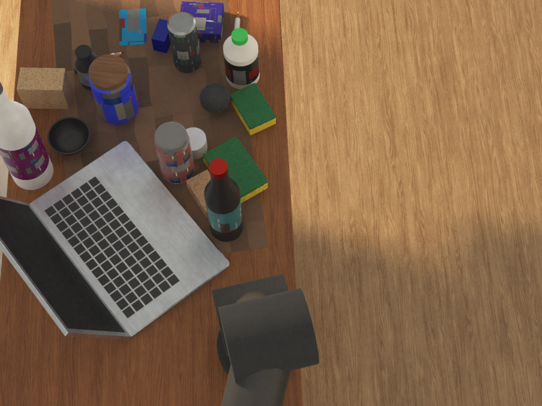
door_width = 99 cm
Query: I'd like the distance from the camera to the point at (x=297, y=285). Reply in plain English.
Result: Maybe 276 cm.
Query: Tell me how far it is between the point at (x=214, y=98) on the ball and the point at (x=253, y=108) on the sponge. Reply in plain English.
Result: Estimated: 8 cm.
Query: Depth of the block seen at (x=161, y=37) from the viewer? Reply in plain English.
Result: The depth is 205 cm.
